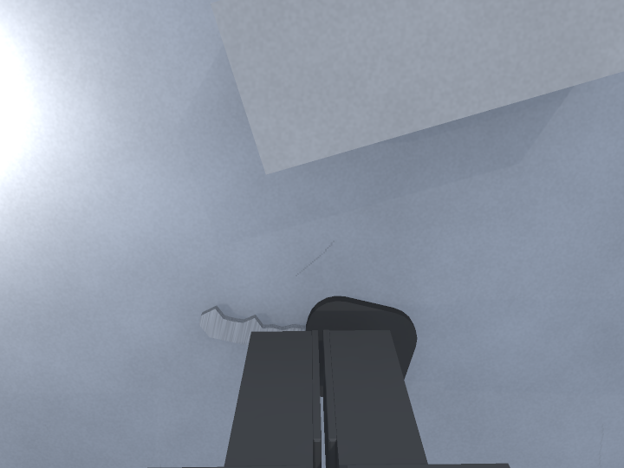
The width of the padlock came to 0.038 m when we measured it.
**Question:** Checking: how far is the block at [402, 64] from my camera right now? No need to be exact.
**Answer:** Around 0.08 m

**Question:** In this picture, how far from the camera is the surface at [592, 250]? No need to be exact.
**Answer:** Around 0.12 m

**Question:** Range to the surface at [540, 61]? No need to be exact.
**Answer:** Around 0.08 m

